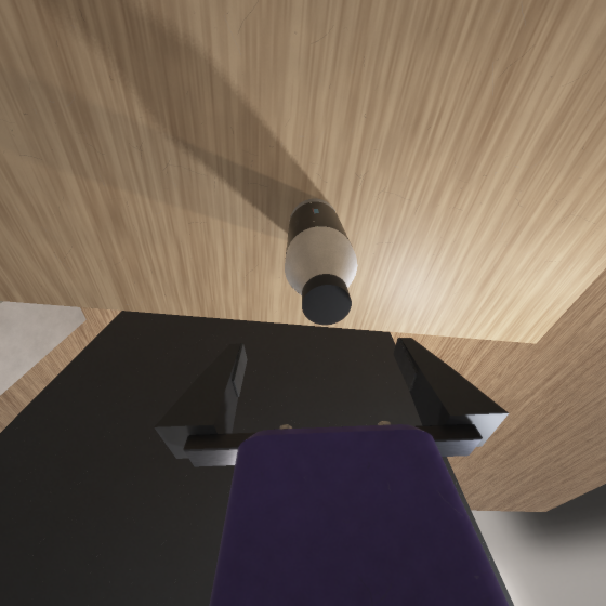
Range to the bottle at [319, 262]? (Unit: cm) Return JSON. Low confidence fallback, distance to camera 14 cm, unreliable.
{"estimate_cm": 15.7}
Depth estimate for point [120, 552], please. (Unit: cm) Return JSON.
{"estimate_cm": 39.7}
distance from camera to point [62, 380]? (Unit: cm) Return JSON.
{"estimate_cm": 62.9}
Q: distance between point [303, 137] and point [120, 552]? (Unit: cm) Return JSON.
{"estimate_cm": 66.1}
